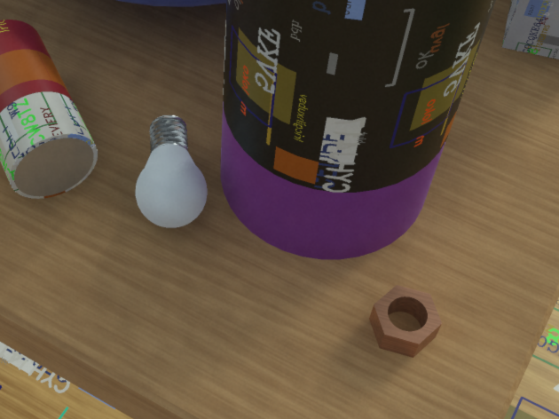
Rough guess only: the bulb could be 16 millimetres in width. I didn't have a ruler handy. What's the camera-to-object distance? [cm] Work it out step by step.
Physical size ≈ 2.1 cm
Edge pixels: (146, 165), (204, 180)
Size in pixels = √((204 - 146)² + (180 - 165)²) = 60 px
Focal length ≈ 950 px
Depth = focal length · physical size / size in pixels = 950 · 2.1 / 60 = 33.2 cm
